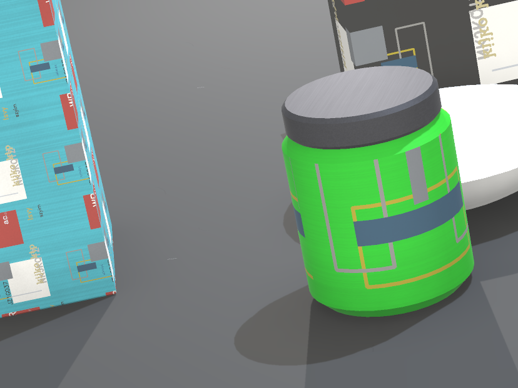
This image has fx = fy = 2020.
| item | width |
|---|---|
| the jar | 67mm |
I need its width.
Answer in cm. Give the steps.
True span ≈ 6.7 cm (your figure)
There's nothing to calculate: the width is 6.7 cm.
